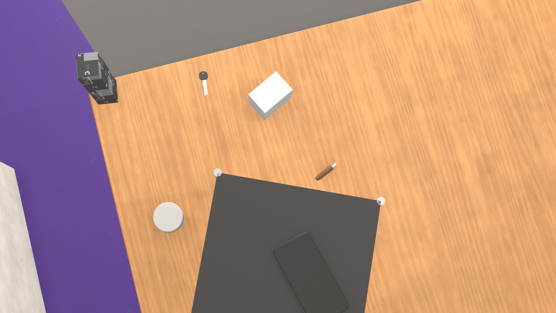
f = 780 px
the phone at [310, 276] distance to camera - 1.29 meters
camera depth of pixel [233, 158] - 1.58 meters
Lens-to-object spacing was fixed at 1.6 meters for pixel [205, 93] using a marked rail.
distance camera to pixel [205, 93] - 1.6 meters
